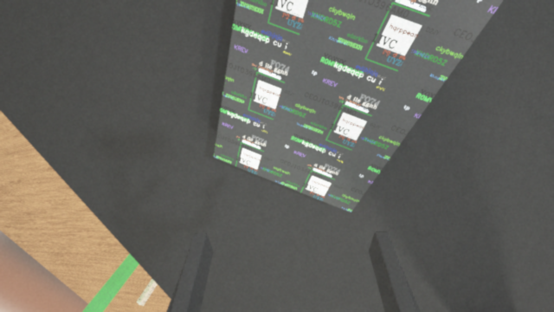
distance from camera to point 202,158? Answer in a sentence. Point 202,158 has a depth from the camera of 35.3 cm.
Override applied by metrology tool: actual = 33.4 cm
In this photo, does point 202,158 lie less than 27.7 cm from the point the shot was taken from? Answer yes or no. No.
